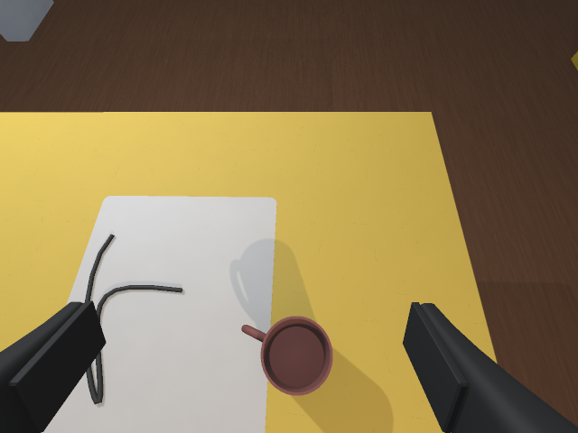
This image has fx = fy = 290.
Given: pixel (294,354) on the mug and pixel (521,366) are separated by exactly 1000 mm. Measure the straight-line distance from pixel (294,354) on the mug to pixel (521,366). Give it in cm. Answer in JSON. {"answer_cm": 100}
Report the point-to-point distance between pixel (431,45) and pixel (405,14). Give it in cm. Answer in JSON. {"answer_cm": 31.7}
